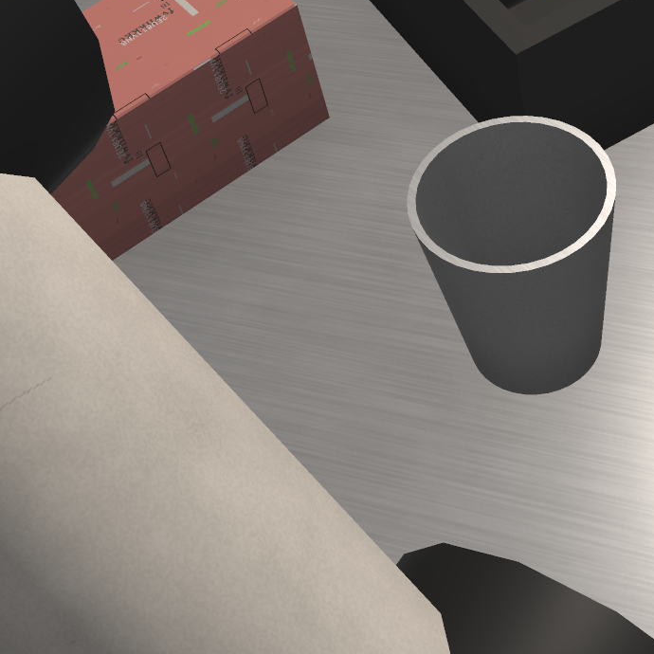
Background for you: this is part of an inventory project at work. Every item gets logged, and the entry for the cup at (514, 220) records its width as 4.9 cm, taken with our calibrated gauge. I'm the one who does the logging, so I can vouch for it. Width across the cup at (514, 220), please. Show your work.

Real size ≈ 4.9 cm (from the question)
No estimate is needed, so the answer is 4.9 cm.
